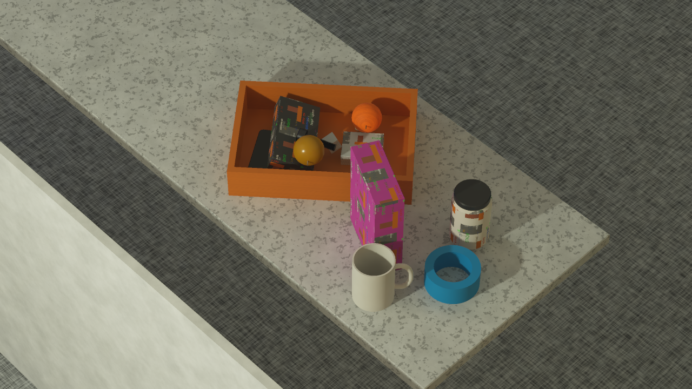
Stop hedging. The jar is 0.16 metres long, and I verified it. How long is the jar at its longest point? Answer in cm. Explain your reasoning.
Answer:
Physical size = 16.0 cm (as stated)
No estimate is needed, so the answer is 16.0 cm.
